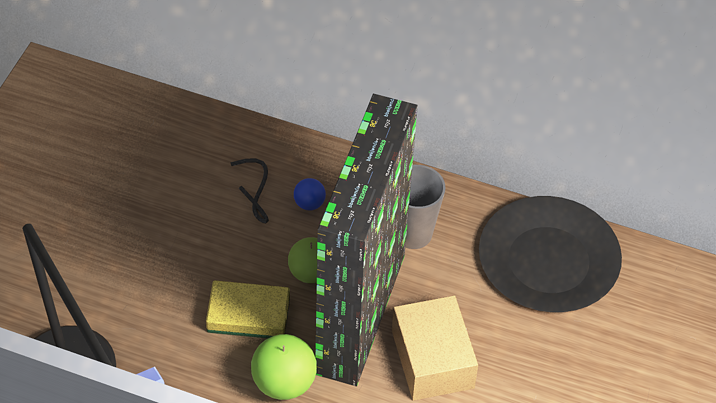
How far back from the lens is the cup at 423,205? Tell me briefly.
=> That's 7.5 ft.
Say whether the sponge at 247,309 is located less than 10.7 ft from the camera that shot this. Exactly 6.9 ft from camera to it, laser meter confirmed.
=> Yes.
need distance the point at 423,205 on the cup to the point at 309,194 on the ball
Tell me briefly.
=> It comes to 0.5 ft.
